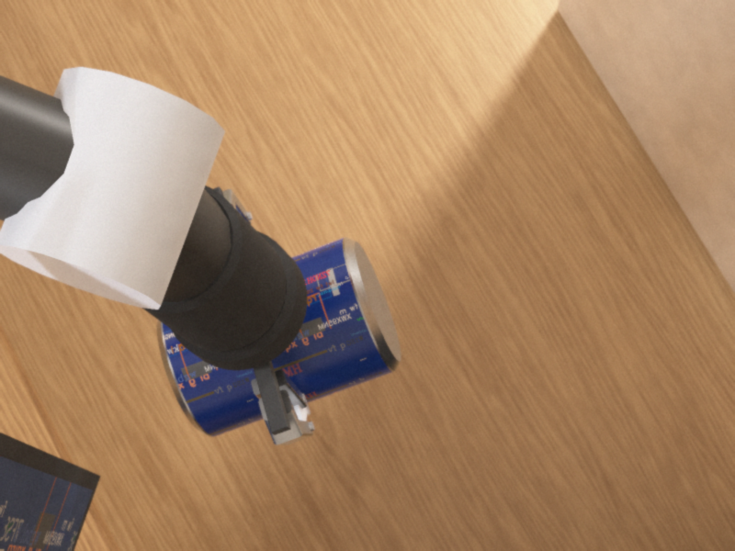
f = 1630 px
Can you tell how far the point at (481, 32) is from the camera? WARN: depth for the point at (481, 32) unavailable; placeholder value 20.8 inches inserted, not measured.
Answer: About 75.5 inches.
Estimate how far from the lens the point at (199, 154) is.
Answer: The camera is 24.5 inches from the point at (199, 154).
